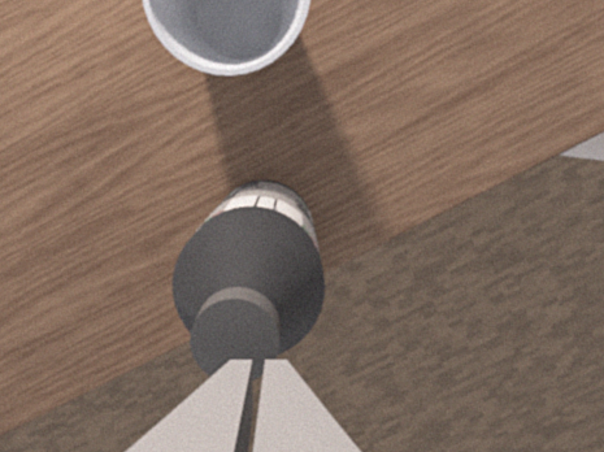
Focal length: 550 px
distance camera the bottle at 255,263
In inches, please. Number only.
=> 8.4
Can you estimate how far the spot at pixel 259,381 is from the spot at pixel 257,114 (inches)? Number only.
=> 36.7
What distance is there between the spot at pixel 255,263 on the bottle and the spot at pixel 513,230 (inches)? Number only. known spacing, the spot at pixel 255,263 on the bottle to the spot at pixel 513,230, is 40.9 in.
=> 40.9
